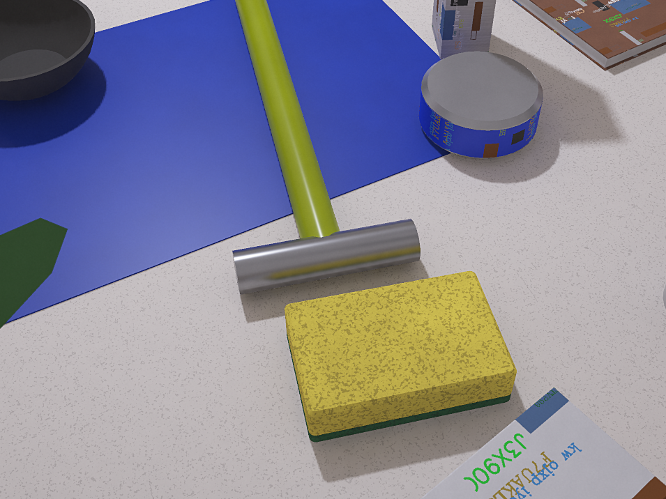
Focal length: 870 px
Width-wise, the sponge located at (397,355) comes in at 7.6 centimeters.
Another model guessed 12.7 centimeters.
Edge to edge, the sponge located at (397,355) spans 7.6 centimeters.
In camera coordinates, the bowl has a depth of 67.9 centimeters.
